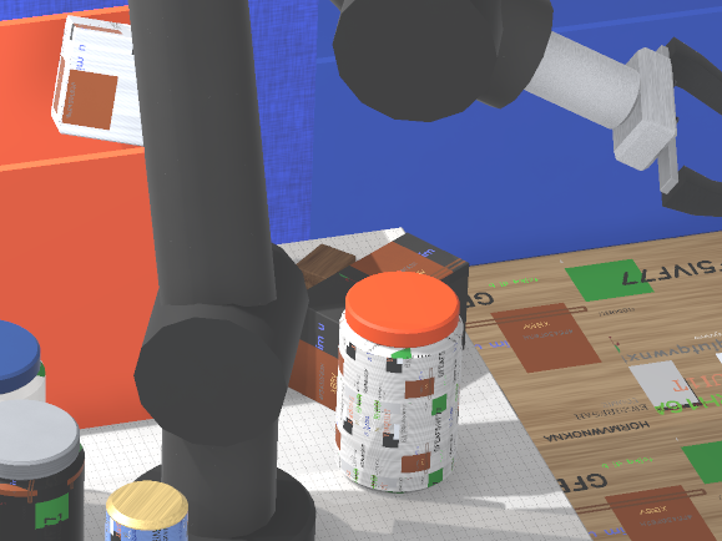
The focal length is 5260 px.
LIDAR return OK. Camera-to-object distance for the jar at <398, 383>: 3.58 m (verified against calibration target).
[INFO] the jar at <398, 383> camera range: 3.58 m.
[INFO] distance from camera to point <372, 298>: 3.59 m.
